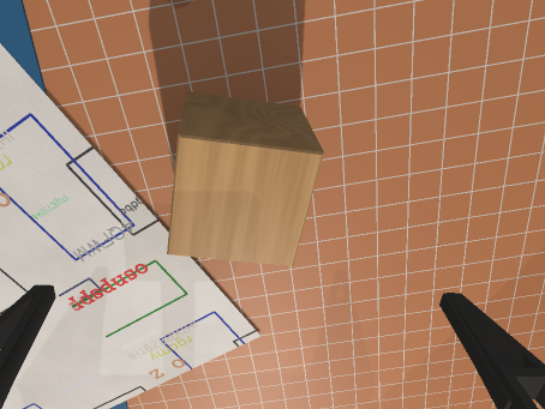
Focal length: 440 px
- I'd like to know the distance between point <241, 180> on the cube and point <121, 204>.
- ~7.2 centimeters
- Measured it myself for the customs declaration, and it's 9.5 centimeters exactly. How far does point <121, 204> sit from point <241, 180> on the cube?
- 9.5 centimeters
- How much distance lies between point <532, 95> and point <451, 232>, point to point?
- ~8.6 centimeters
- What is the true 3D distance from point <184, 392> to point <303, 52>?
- ~25.8 centimeters
